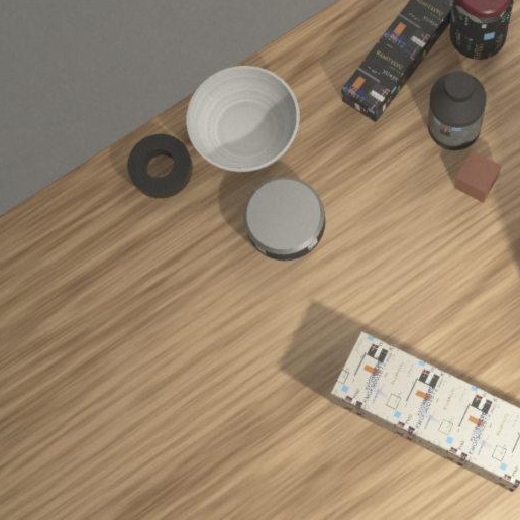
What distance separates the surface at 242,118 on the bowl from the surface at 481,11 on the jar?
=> 0.29m
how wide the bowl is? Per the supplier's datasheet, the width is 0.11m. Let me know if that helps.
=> 0.11m
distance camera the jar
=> 1.21m
